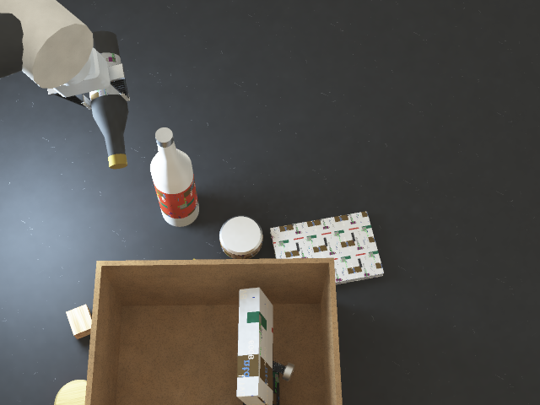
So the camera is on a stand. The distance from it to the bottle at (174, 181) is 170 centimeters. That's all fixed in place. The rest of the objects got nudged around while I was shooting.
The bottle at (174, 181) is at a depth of 170 centimeters.
